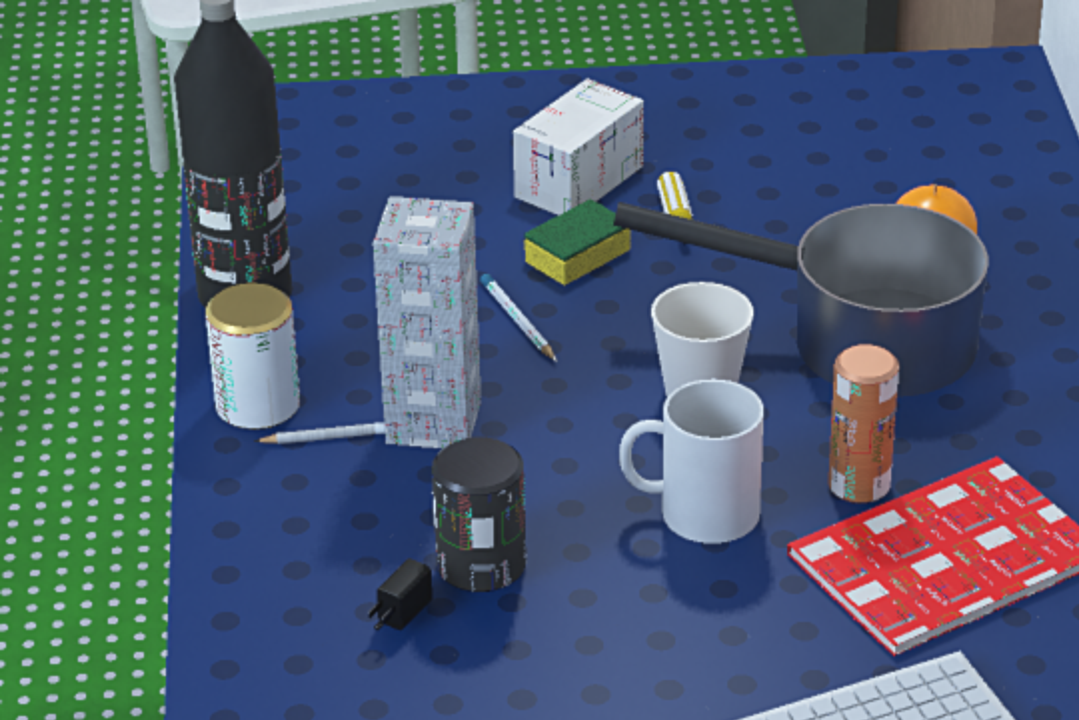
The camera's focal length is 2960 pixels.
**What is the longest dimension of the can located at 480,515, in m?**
0.13 m.

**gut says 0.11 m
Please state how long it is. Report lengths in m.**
0.13 m.

